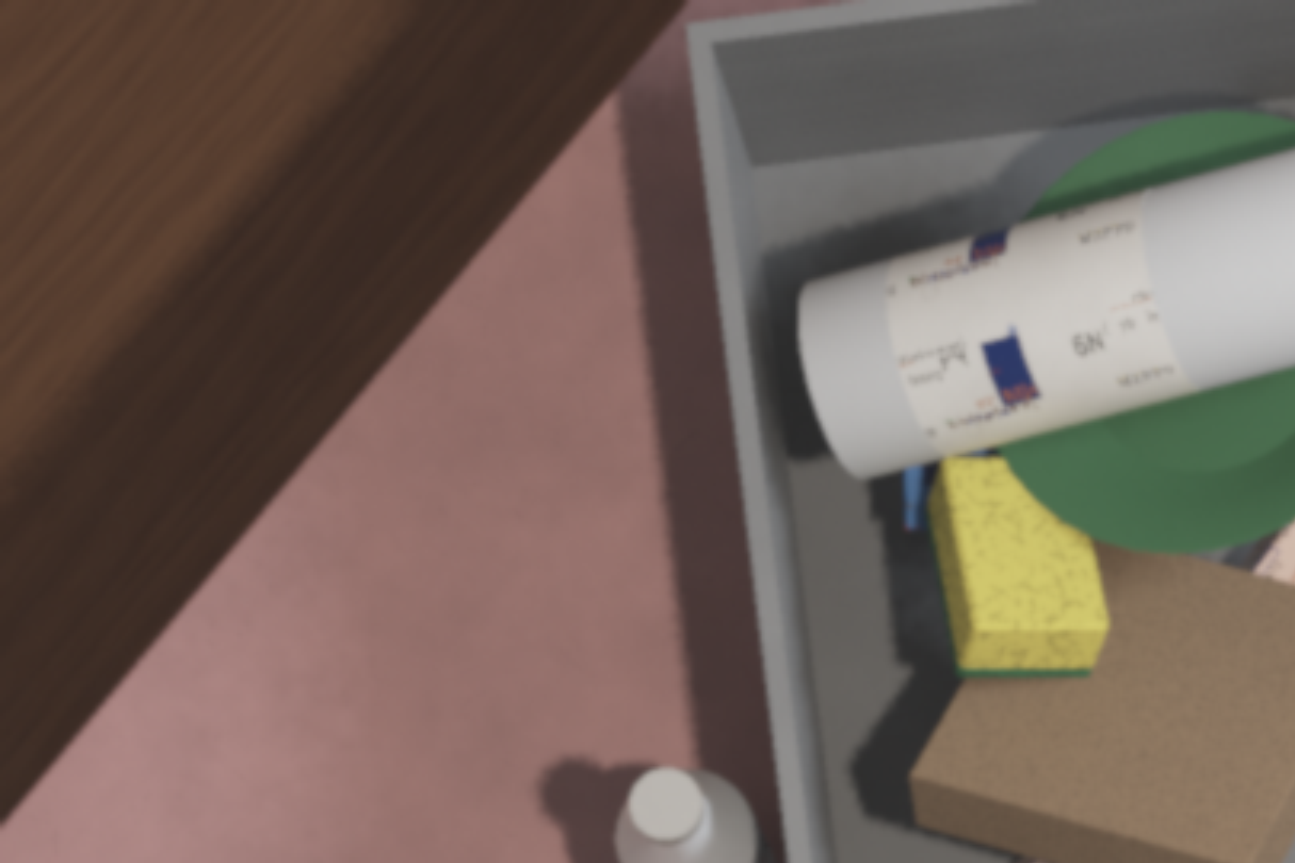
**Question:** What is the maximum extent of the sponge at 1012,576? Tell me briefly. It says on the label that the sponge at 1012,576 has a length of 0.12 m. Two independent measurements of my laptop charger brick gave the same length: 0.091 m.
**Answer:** It's 0.12 m long.

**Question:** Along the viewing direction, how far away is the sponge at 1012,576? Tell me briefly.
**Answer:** It's 3.56 m away.

